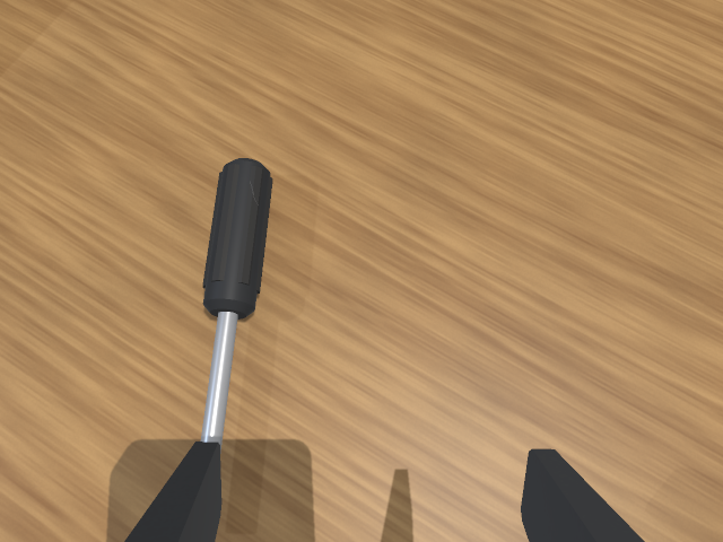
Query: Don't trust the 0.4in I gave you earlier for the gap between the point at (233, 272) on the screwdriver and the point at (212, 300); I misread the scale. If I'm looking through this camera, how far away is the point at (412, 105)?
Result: Maybe 11.3in.
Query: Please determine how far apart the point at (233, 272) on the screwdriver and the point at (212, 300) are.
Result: It's about 0.5in.
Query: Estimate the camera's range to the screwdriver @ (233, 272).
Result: About 9.3in from the camera.
